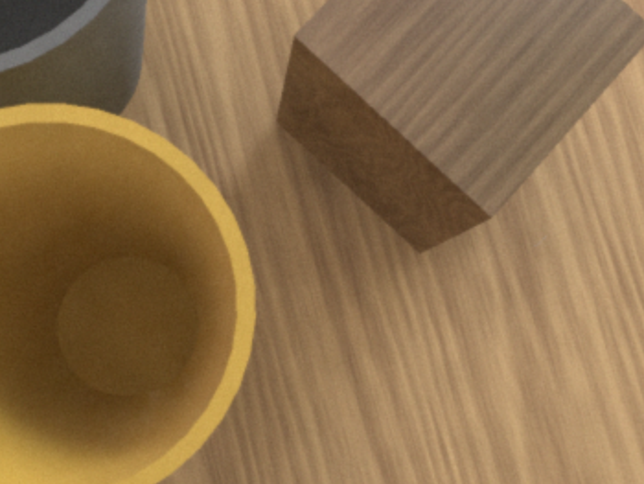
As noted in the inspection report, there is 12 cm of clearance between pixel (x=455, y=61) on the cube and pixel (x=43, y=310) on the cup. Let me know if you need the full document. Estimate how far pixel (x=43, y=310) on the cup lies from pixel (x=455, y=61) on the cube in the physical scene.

It comes to 12 cm.

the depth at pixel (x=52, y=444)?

That's 13.5 cm.

